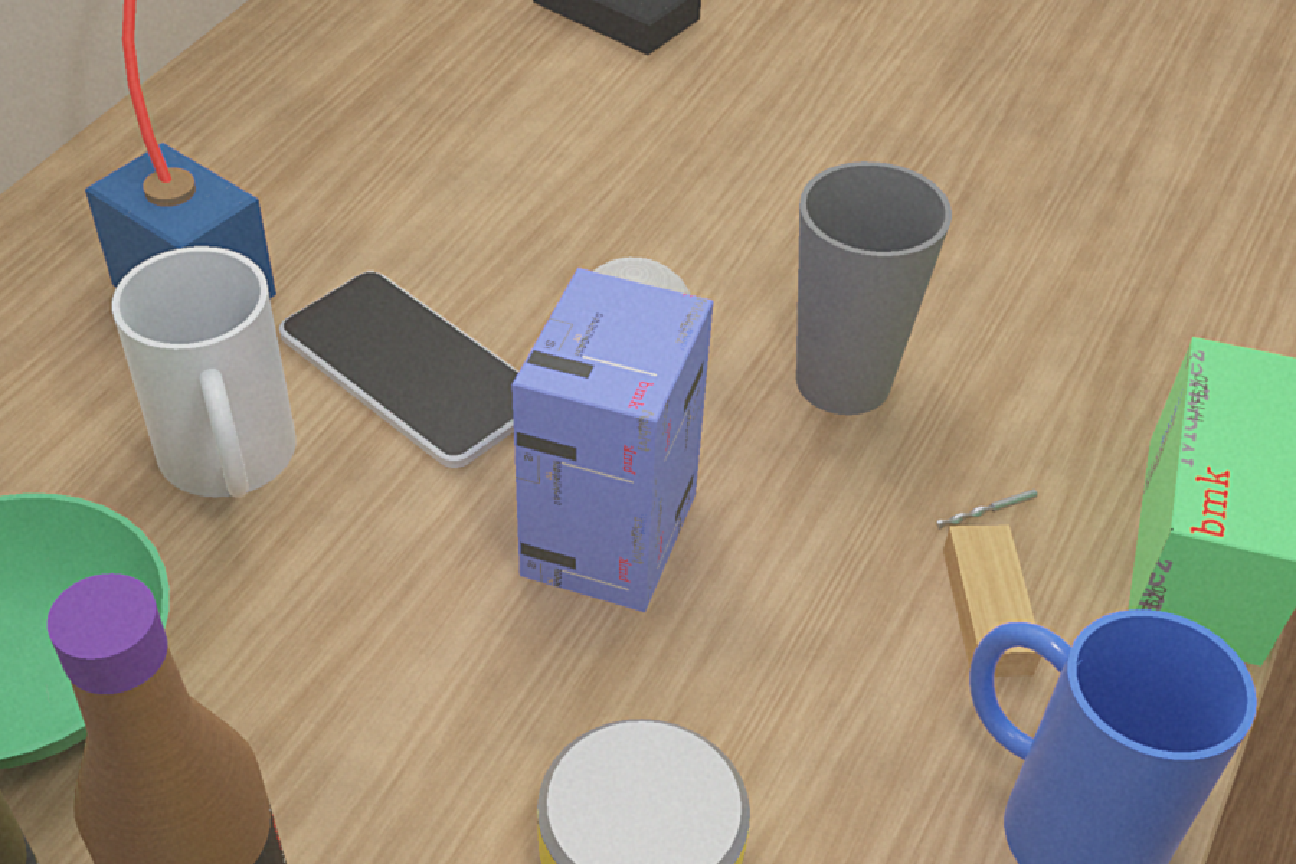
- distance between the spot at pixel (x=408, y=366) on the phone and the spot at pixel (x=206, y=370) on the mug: 14 cm.
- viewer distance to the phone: 82.3 cm.
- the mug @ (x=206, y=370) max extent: 12.3 cm.
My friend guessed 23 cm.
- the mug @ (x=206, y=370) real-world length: 12.3 cm.
